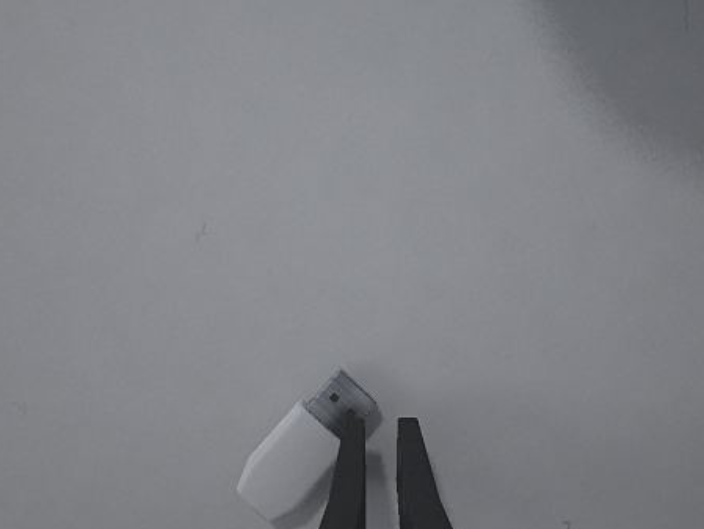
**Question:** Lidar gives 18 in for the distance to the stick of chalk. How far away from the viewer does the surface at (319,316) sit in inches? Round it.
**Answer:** 4 in

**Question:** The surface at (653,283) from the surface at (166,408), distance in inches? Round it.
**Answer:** 5 in

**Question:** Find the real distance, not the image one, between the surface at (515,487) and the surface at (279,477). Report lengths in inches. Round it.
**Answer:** 2 in

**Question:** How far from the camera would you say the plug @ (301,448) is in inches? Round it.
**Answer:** 4 in

